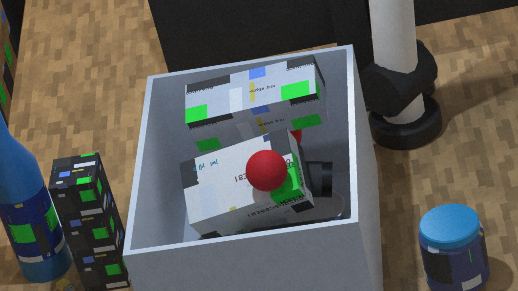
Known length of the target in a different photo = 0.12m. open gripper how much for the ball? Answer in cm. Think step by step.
Depth ≈ 223.4 cm
Endpoints: (245, 170), (287, 170)
Span in the image = 287 - 245 = 42 px
Focal length ≈ 1670 px
Actual span = depth · span in the image / focal length = 223.4 · 42 / 1670 = 5.6 cm
